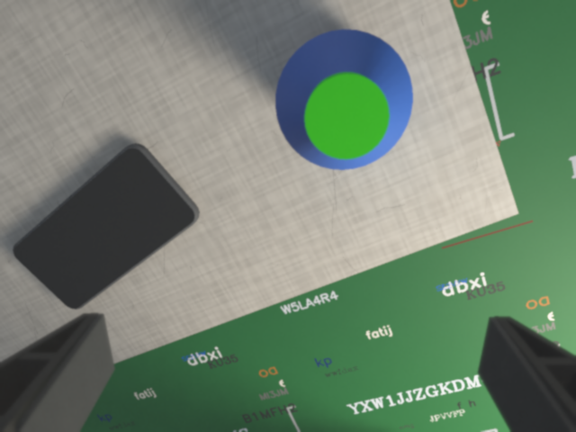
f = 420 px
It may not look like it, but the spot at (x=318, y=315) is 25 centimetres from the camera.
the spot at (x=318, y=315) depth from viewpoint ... 25 centimetres
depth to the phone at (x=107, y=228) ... 23.3 centimetres
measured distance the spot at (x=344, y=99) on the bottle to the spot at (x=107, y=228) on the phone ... 17.4 centimetres
